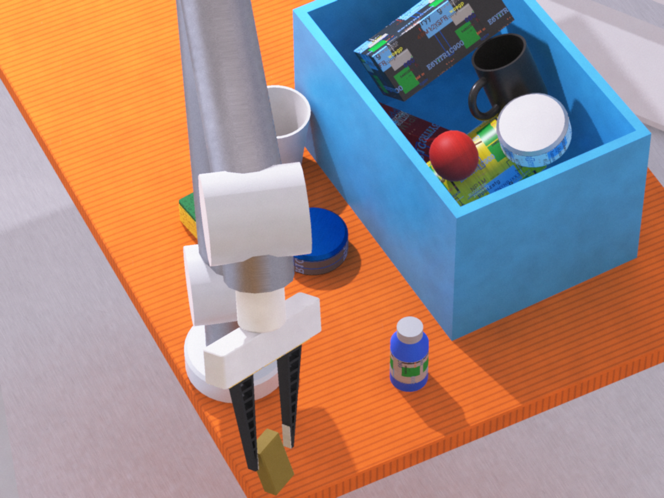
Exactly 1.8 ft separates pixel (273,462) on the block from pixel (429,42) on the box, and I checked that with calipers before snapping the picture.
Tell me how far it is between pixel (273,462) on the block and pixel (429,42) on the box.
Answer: 1.8 ft
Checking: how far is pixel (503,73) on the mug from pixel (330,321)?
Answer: 1 ft
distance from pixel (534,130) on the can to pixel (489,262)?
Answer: 0.5 ft
